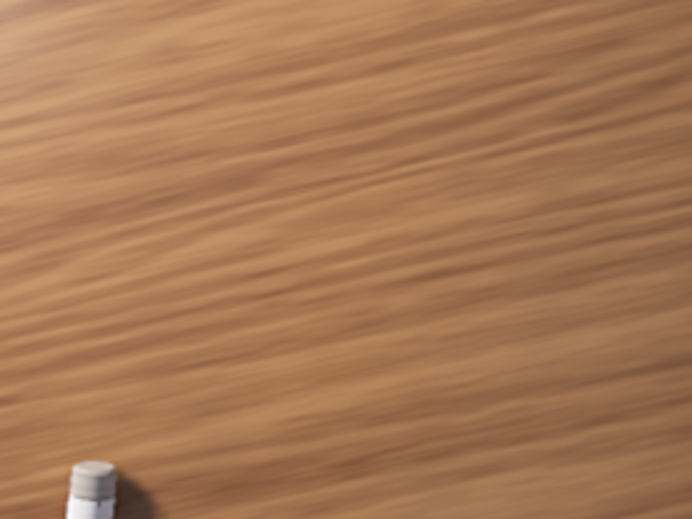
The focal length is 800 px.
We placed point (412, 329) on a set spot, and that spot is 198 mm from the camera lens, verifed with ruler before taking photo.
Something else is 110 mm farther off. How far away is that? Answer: 308 mm
